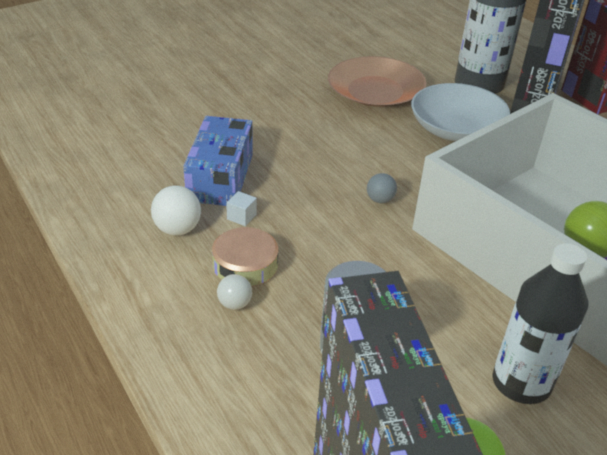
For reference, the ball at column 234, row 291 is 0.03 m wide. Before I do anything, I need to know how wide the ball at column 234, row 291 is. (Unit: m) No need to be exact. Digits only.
0.03
